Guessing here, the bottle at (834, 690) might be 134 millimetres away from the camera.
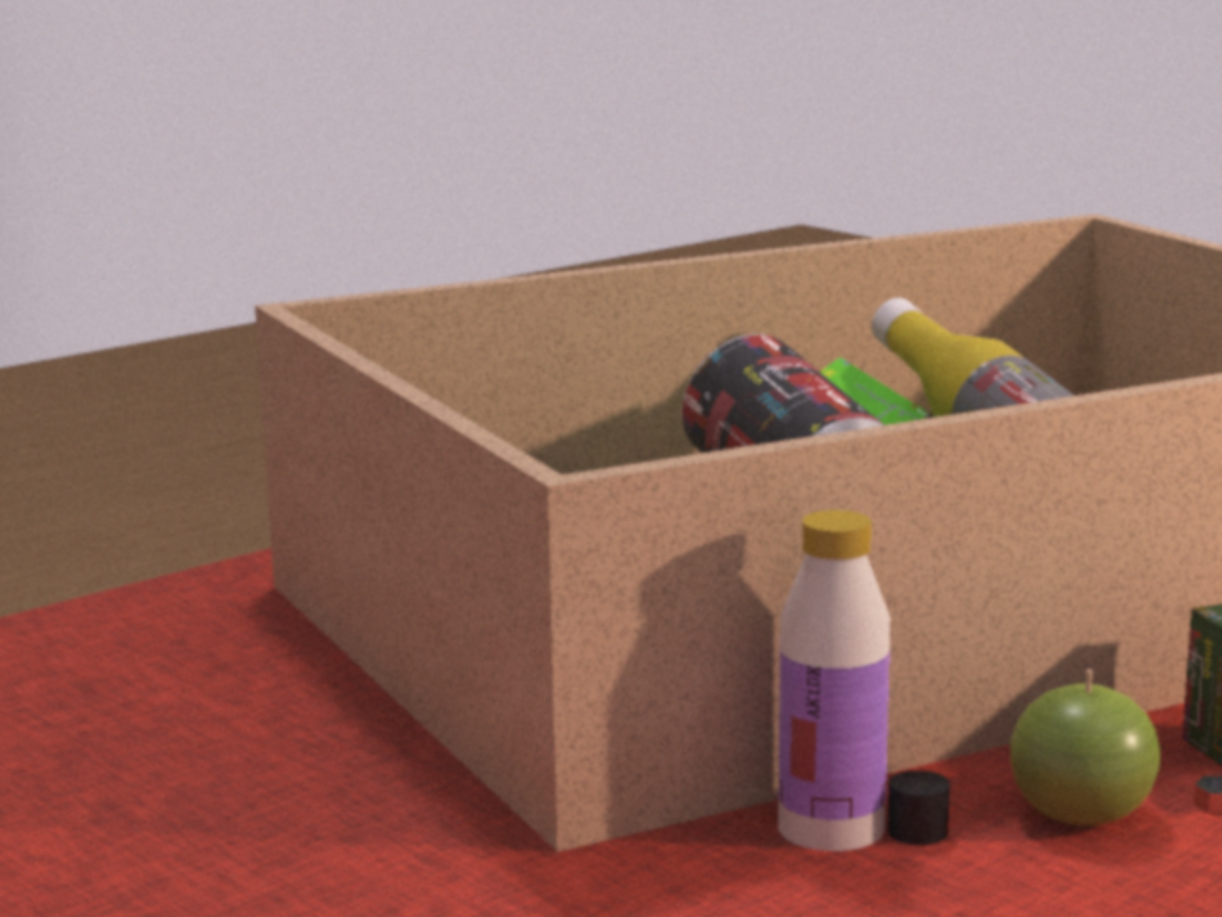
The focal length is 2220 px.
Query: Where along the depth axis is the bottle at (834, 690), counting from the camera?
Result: 964 millimetres
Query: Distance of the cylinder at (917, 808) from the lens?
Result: 987 millimetres
